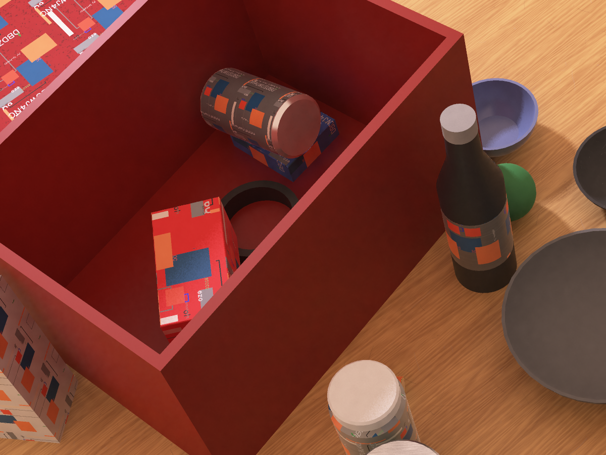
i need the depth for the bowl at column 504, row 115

1417 millimetres.

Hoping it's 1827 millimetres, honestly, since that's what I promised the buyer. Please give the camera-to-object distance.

1417 millimetres.

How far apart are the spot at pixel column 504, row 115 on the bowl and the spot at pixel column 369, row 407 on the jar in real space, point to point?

434 millimetres.

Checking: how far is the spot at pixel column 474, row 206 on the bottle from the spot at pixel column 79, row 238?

426 millimetres.

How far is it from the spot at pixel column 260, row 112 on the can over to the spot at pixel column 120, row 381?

307 millimetres.

